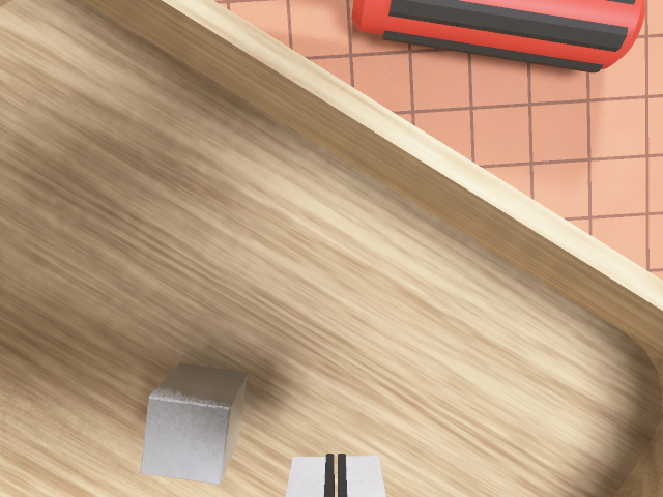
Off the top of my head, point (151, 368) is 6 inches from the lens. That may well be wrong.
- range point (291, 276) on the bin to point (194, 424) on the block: 2.1 inches
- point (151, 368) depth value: 6.5 inches
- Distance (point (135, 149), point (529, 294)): 5.3 inches
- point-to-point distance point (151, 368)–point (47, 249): 2 inches
